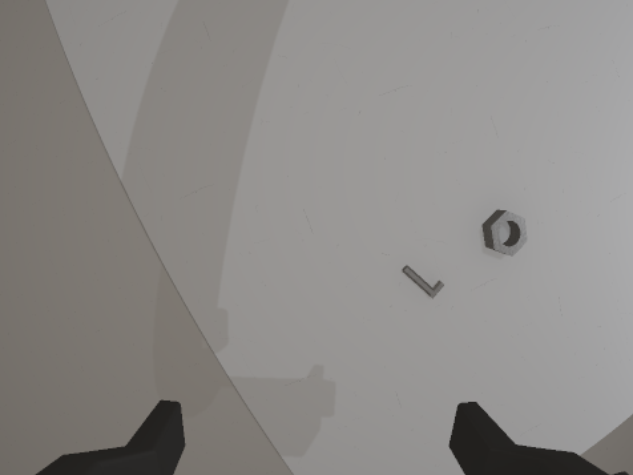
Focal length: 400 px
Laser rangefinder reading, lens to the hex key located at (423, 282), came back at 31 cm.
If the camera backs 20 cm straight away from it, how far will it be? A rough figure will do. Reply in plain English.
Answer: That comes to 51 cm.
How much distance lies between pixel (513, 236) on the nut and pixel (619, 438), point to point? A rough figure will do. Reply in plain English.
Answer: It comes to 164 cm.
